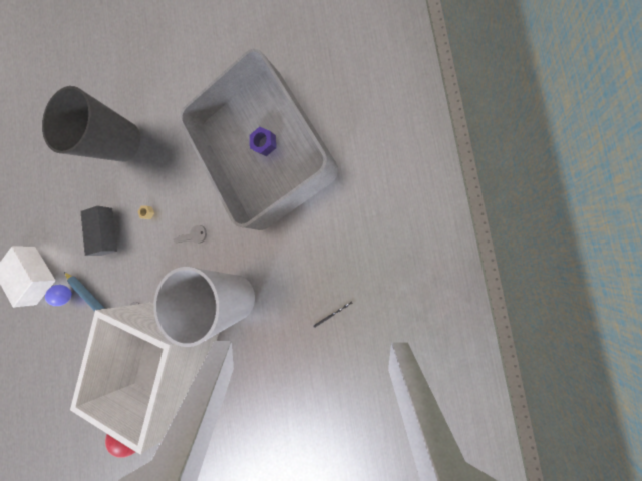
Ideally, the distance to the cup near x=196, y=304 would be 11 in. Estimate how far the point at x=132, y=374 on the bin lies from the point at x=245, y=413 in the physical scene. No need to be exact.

6 in

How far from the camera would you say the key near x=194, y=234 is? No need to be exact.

16 in

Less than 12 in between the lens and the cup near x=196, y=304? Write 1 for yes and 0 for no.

0

